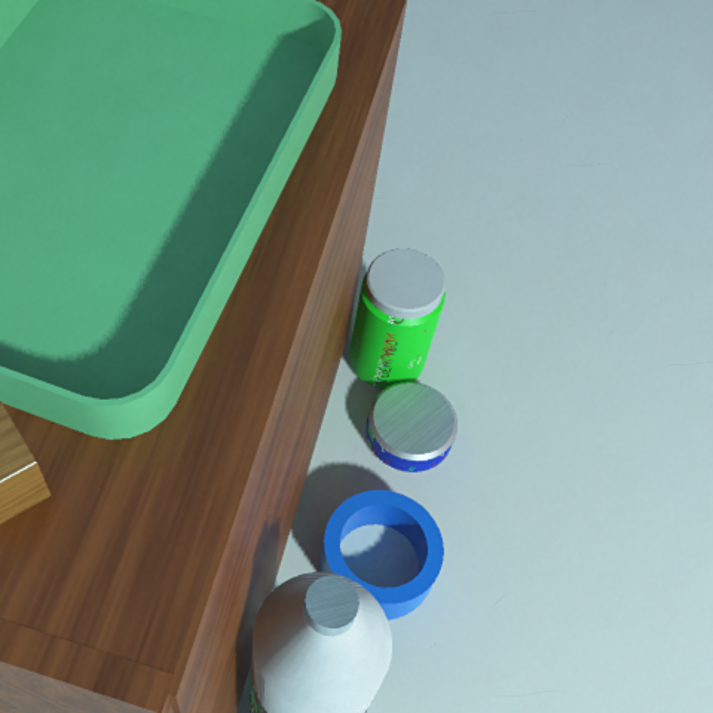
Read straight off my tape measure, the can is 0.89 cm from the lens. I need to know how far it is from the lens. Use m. About 0.894 m, going by the photo. Is 0.89 cm a typo?
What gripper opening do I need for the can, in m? approx. 0.082 m
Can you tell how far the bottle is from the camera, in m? approx. 0.543 m
